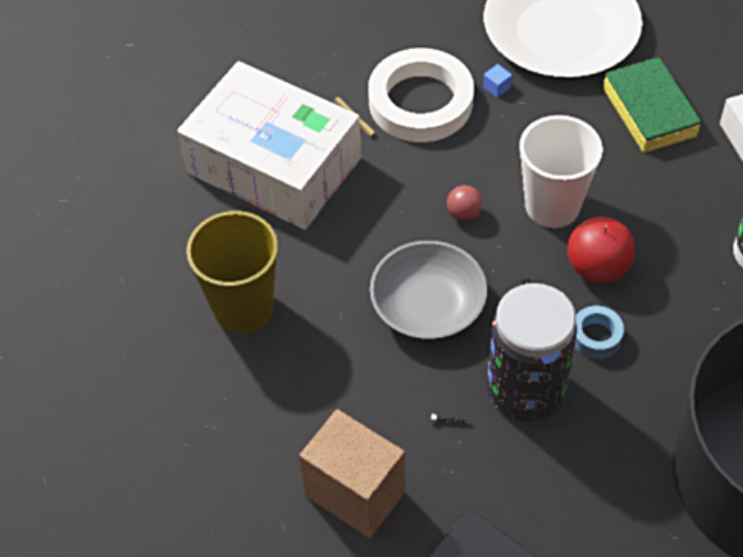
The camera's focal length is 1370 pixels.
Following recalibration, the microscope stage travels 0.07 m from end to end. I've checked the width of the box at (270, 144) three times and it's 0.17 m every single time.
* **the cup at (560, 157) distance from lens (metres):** 1.45
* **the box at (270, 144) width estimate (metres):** 0.17
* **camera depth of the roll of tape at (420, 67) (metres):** 1.57
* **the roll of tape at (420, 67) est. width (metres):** 0.11
